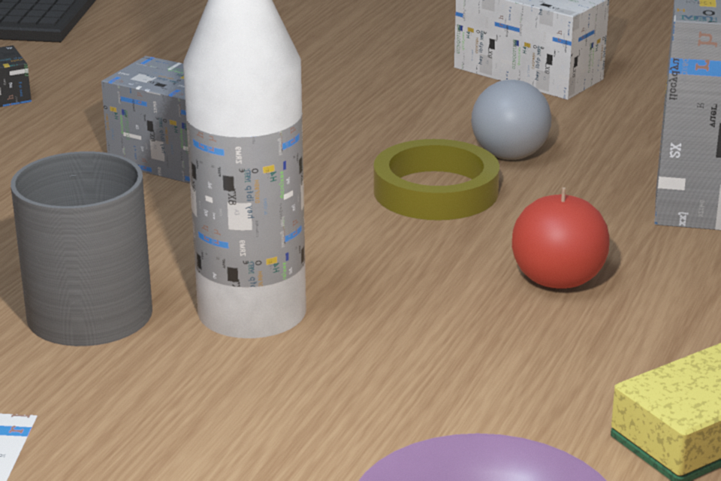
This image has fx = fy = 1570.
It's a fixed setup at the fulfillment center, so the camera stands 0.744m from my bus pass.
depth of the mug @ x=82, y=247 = 1.026m
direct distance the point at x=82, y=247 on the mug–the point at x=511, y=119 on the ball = 0.408m
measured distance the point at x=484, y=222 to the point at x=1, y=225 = 0.375m
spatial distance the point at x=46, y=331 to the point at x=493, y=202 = 0.379m
